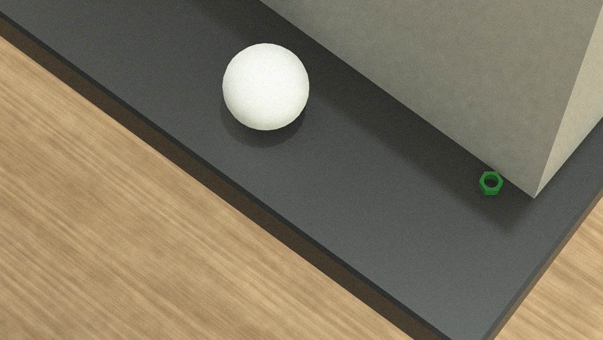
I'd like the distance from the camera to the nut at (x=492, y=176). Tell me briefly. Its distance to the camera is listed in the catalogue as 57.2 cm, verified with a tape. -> The answer is 57.2 cm.
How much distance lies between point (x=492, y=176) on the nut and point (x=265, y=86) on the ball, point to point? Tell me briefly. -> It comes to 10.1 cm.
